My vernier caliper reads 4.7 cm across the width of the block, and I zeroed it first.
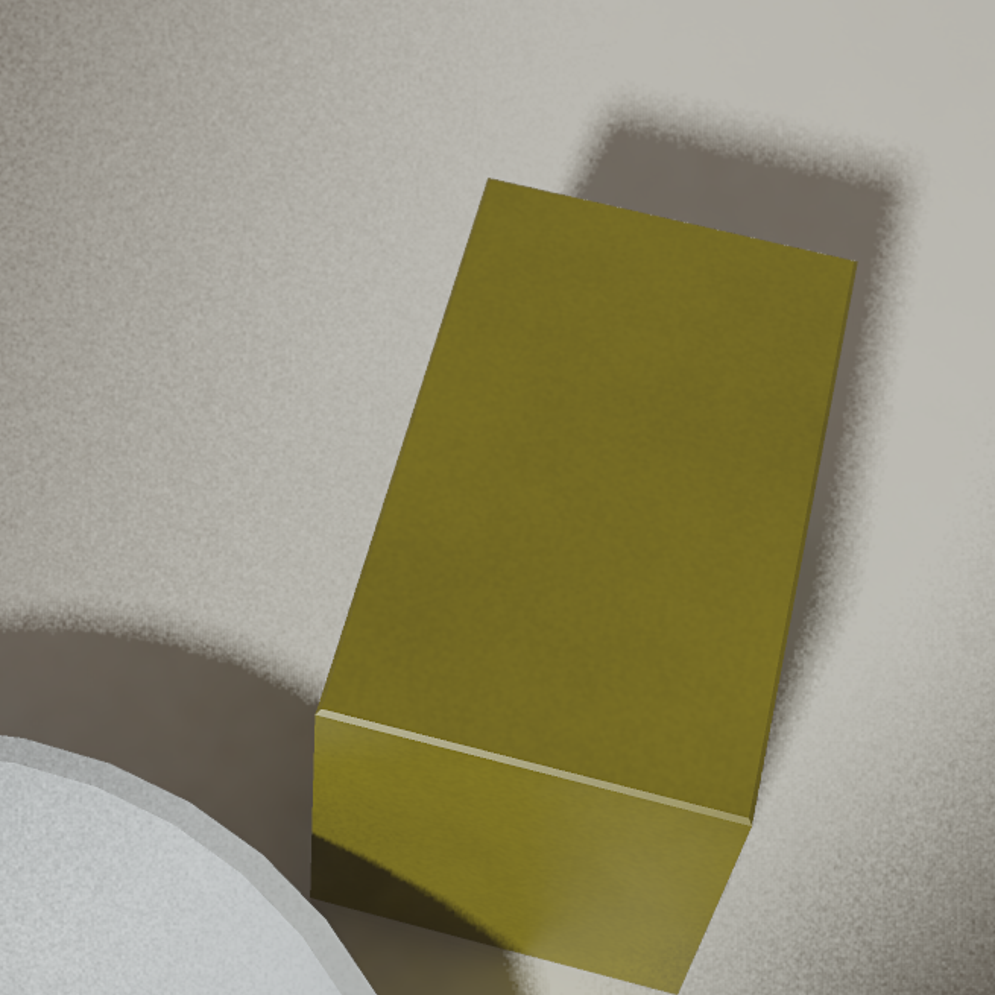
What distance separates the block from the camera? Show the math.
True size ~ 4.7 cm (your figure)
Edges: (377, 525), (787, 633)
Size in pixels = sqrt((787 - 377)**2 + (633 - 525)**2) = 424 px
Focal length ~ 2120 px
Distance from the camera = focal length * true size / size in pixels = 2120 * 4.7 / 424 = 23.5 cm
